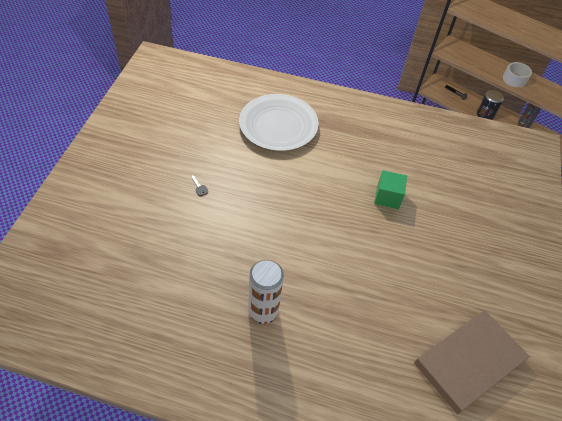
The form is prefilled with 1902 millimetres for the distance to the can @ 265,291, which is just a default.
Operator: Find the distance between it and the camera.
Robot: ~815 millimetres
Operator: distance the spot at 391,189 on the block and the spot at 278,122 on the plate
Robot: ~308 millimetres
